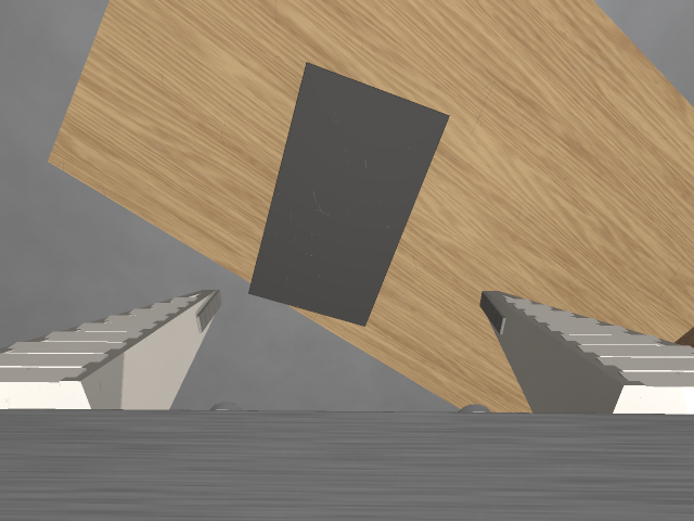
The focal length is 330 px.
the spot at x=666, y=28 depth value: 29.3 centimetres
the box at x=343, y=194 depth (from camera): 30.6 centimetres
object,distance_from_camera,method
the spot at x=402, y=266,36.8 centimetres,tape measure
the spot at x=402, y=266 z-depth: 36.8 centimetres
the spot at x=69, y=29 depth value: 28.9 centimetres
